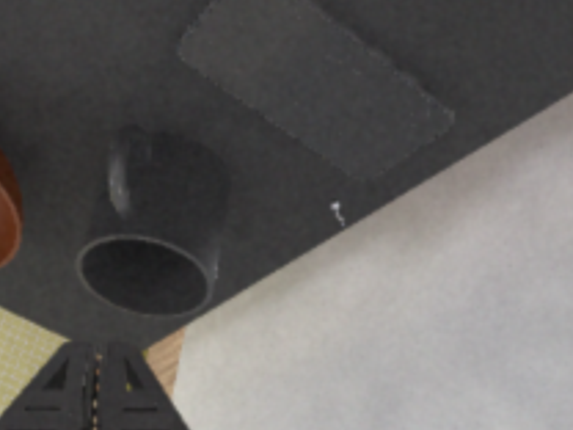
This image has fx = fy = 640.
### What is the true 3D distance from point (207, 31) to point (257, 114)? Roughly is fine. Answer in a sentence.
The straight-line distance between point (207, 31) and point (257, 114) is 7 centimeters.

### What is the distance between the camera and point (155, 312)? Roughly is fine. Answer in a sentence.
In camera coordinates, point (155, 312) has a depth of 40 centimeters.

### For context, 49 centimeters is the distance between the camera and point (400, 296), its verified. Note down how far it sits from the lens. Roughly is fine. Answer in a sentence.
Relative to the camera, point (400, 296) sits at a depth of 49 centimeters.

